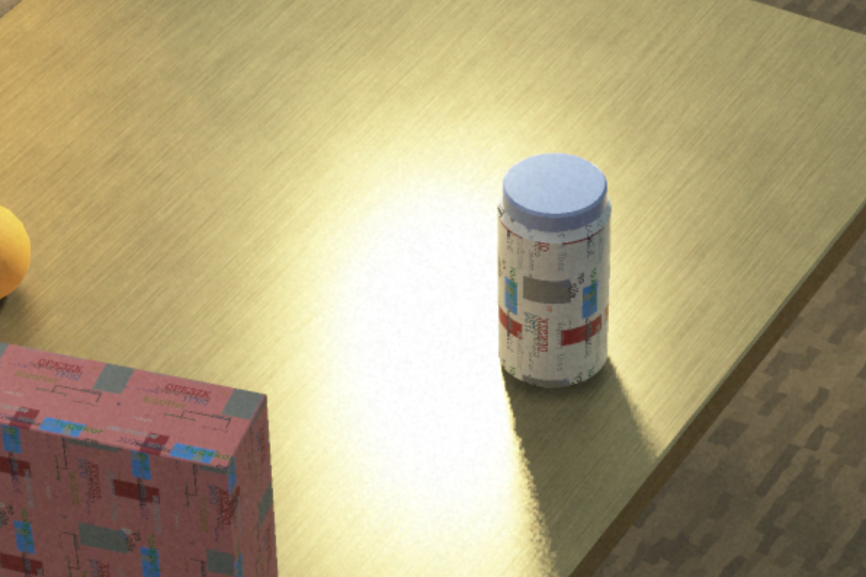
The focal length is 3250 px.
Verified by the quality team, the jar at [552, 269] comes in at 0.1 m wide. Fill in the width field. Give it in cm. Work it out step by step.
Physical size ≈ 10.0 cm (given)
So the width is 10.0 cm.
